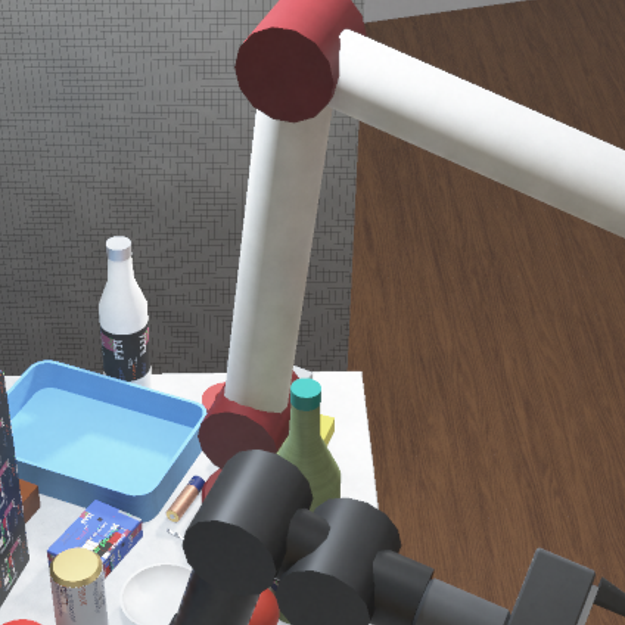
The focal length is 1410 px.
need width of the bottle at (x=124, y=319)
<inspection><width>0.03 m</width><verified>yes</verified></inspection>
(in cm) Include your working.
Actual size = 3.0 cm, as given
Answer: 3.0 cm
